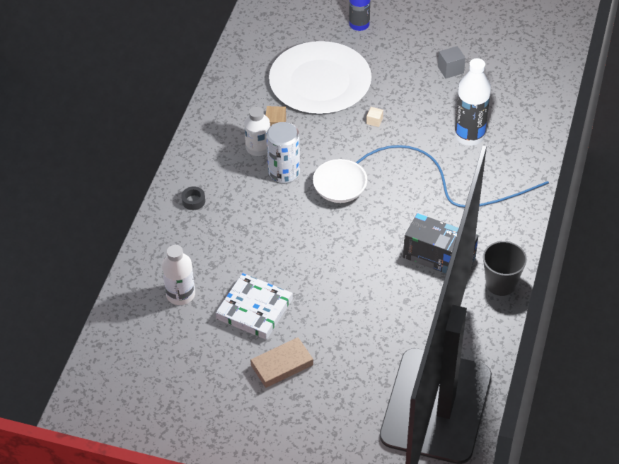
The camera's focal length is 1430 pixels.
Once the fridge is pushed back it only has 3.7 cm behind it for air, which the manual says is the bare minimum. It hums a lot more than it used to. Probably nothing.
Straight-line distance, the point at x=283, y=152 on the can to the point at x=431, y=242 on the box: 36 cm.
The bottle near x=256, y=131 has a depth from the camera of 295 cm.
